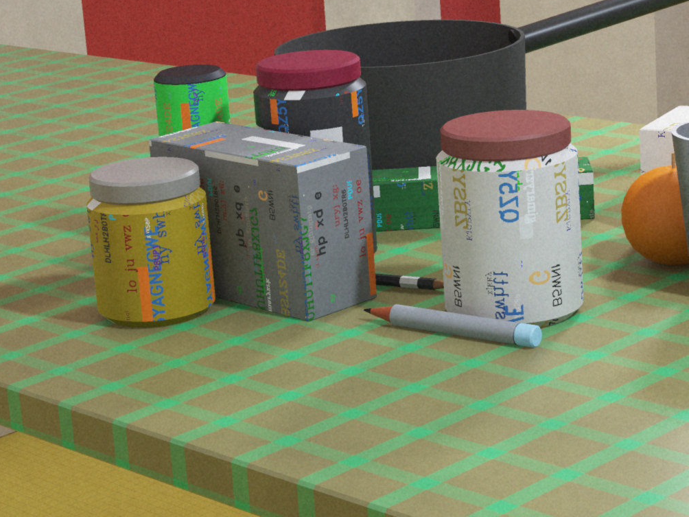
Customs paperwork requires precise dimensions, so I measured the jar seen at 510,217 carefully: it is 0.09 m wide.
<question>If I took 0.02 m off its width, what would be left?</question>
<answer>0.07 m</answer>
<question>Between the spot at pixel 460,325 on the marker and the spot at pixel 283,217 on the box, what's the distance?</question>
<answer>0.15 m</answer>
